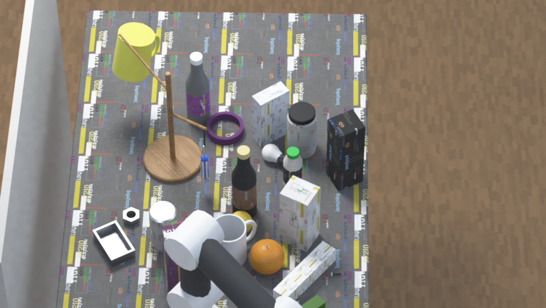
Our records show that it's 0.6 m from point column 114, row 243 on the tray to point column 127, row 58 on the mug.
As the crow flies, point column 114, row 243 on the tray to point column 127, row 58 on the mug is 0.6 m.
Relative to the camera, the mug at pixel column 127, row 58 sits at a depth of 7 m.
